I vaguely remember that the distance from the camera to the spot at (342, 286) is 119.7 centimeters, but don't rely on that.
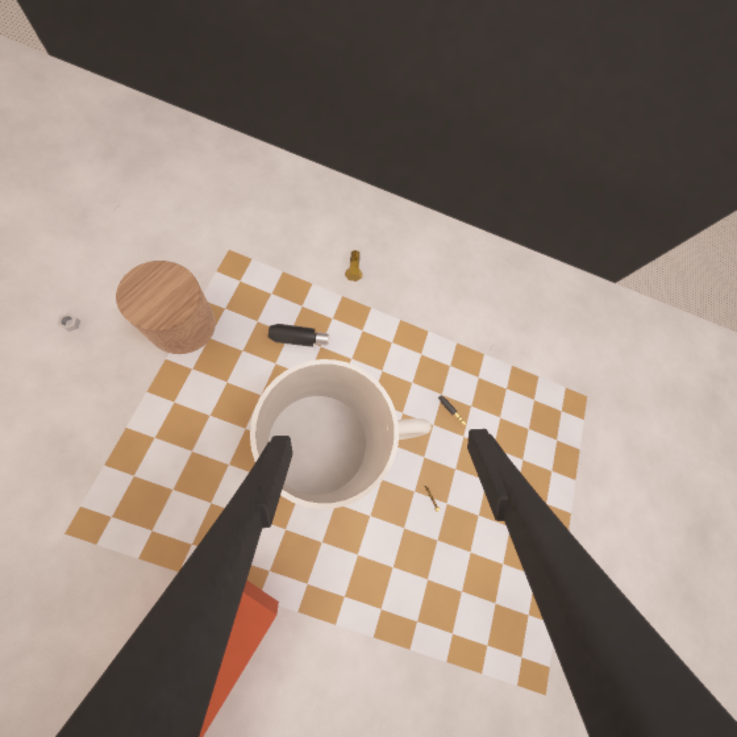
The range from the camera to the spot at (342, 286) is 37.1 centimeters.
